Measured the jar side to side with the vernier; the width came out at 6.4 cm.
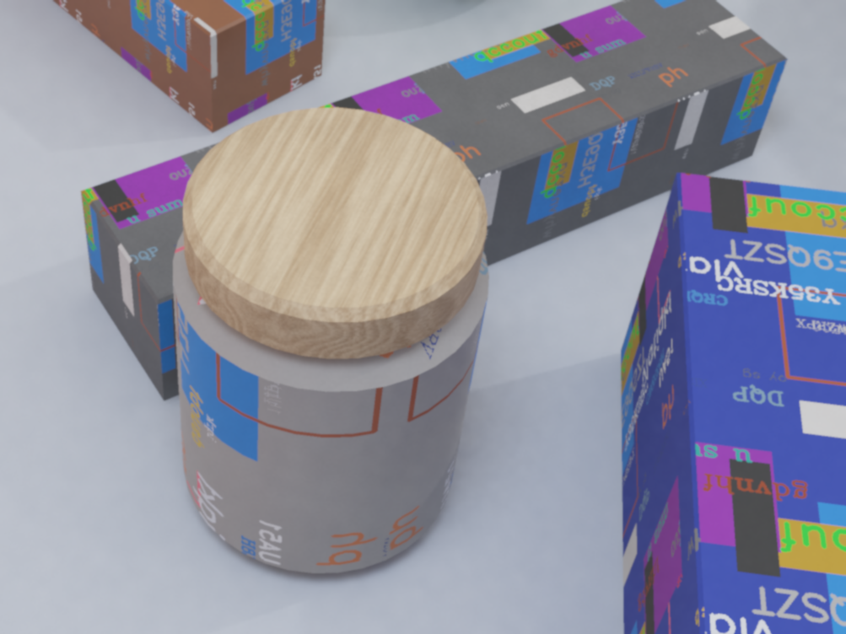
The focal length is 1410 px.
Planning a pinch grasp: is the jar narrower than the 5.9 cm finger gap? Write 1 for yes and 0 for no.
0
